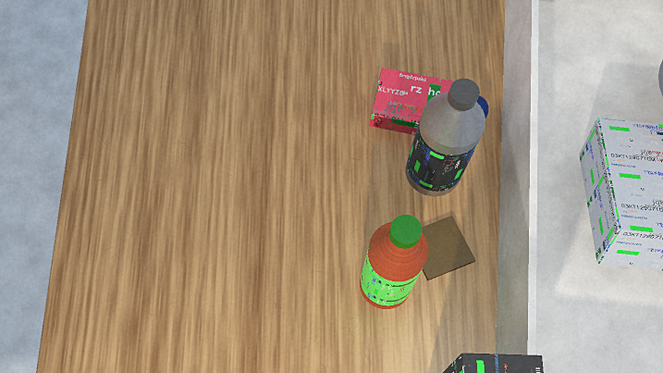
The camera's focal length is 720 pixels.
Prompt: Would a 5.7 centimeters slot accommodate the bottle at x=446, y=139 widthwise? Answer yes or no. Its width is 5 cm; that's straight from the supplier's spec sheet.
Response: Yes

